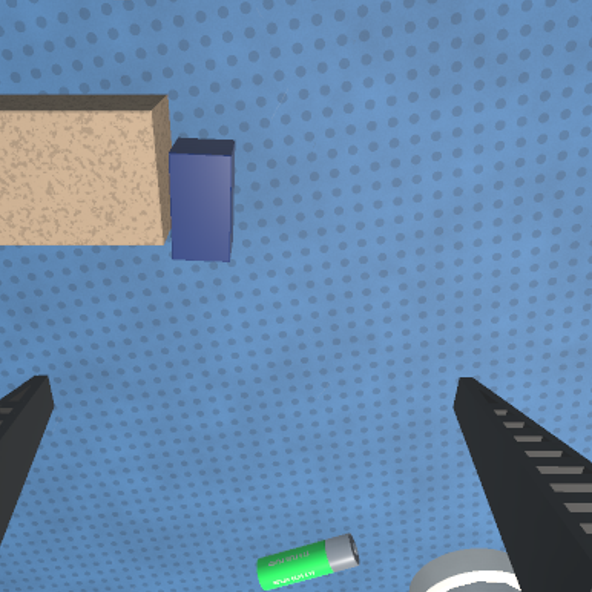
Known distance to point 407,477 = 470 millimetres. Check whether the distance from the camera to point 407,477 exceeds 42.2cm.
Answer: yes
